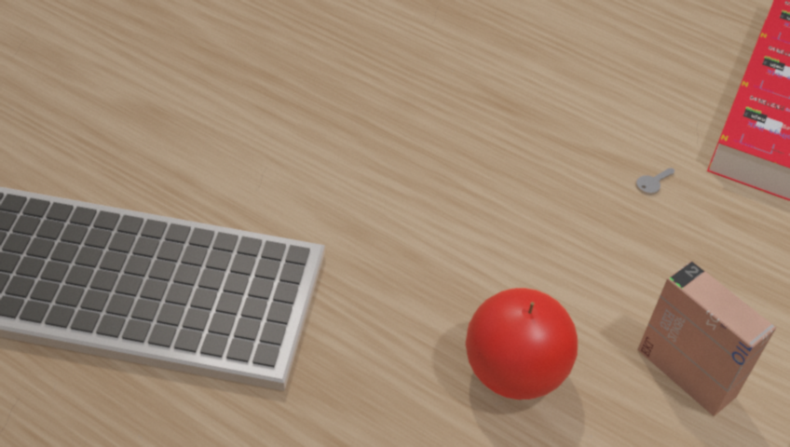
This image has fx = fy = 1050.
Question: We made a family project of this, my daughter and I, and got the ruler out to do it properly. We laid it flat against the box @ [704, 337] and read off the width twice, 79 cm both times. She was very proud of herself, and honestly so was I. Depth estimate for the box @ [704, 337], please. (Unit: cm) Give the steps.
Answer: 79 cm can't be right, so I'll go by the picture.
Physical size ≈ 7.9 cm
Edges: (657, 302), (749, 375)
Size in pixels = √((749 - 657)² + (375 - 302)²) = 117 px
Distance = focal length × physical size / size in pixels = 1050 × 7.9 / 117 = 70.9 cm
